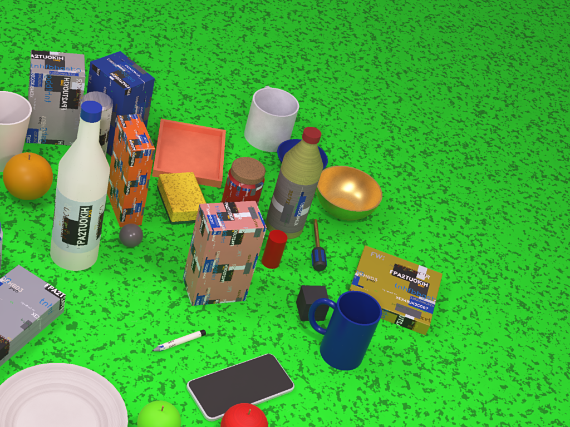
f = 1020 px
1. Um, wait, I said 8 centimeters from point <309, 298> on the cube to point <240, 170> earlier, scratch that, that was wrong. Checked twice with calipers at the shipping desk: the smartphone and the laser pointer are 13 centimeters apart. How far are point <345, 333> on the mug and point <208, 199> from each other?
41 centimeters
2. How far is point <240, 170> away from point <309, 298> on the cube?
24 centimeters
